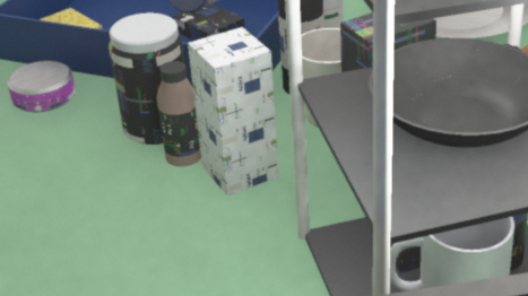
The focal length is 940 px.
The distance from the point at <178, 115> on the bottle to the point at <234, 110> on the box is 99 millimetres.
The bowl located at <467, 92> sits 907 millimetres from the camera.
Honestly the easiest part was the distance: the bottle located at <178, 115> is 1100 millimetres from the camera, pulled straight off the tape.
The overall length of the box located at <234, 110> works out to 186 millimetres.
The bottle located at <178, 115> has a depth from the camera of 1100 millimetres.
